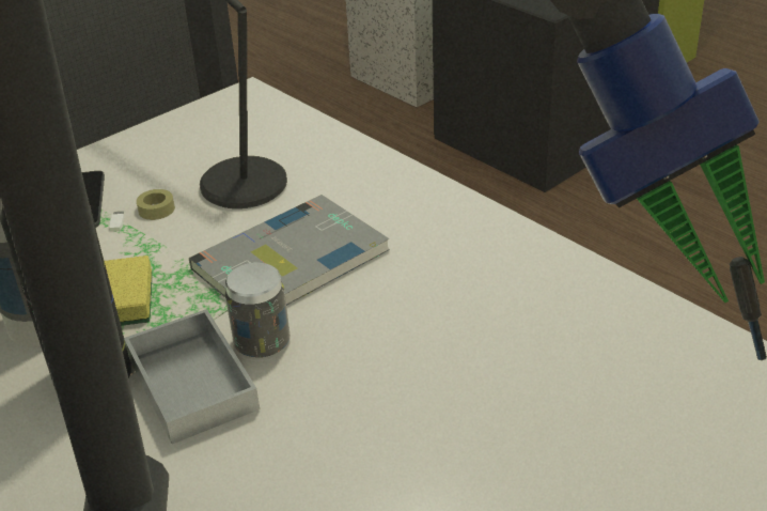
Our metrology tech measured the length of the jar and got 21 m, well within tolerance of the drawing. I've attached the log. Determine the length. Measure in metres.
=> Roughly 0.11 m. The 21 m figure must have the wrong number or unit.
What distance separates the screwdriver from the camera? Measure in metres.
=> Roughly 0.848 m
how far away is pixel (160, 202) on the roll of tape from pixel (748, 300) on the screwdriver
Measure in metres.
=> Roughly 0.911 m
